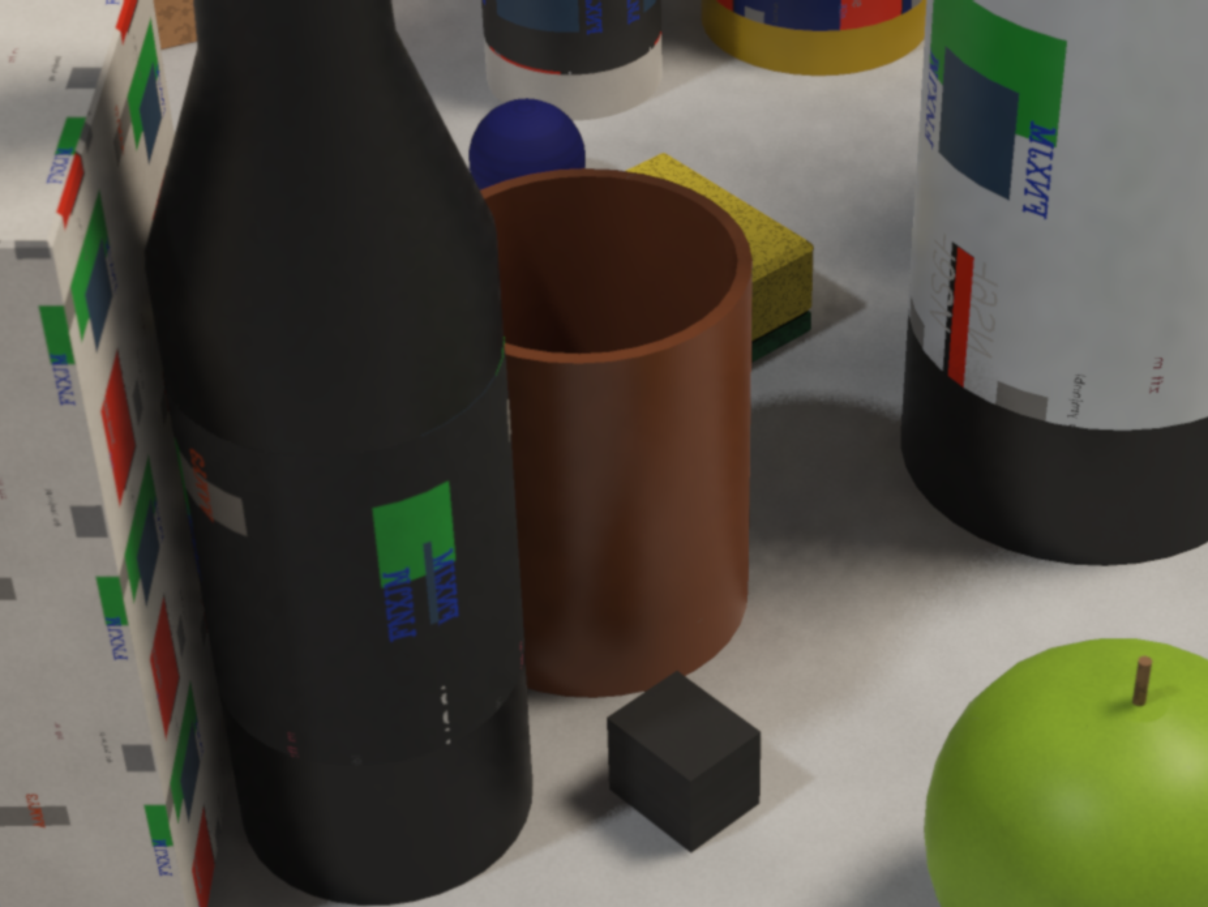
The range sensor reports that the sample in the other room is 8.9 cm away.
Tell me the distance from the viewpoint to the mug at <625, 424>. About 50.3 cm.
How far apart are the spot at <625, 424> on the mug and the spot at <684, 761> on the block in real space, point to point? About 6.8 cm.
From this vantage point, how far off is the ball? About 66.7 cm.
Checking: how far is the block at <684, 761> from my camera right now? About 50.7 cm.
